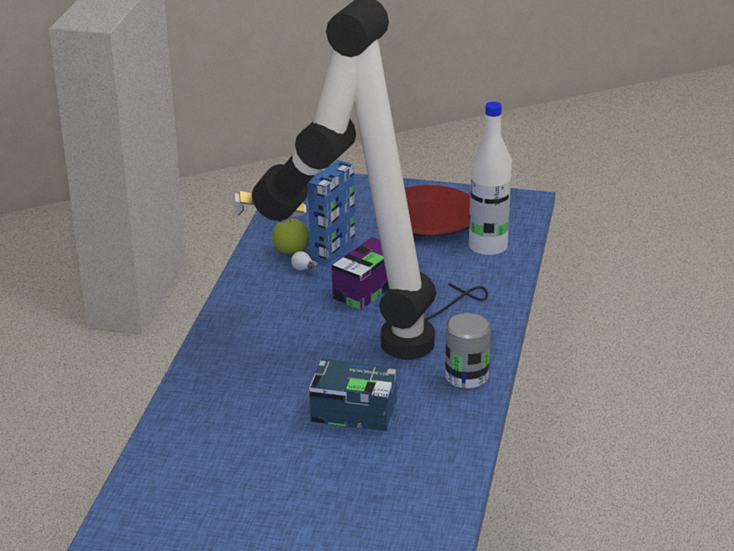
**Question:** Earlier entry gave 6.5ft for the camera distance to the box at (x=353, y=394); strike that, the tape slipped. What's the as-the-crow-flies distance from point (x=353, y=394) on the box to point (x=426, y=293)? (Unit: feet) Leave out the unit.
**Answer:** 0.9

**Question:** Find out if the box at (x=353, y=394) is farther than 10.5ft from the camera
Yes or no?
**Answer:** no

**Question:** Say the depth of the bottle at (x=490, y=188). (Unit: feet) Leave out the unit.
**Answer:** 9.5

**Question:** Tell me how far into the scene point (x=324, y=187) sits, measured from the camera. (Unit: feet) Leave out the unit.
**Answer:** 9.3

